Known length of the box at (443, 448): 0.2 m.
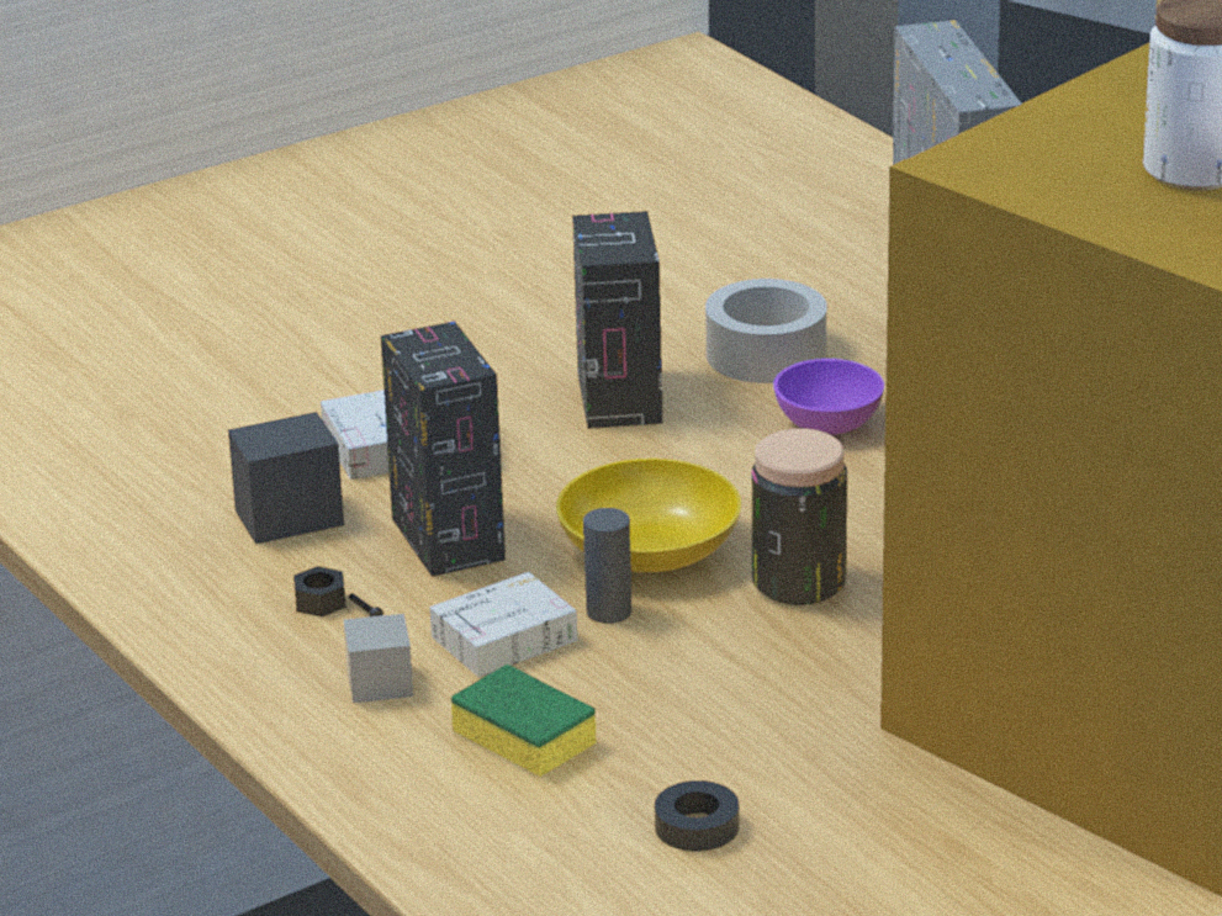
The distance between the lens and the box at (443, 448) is 2.83 m.
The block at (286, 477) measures 0.09 m across.
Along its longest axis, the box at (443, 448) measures 0.2 m.
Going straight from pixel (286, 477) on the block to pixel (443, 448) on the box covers 0.16 m.
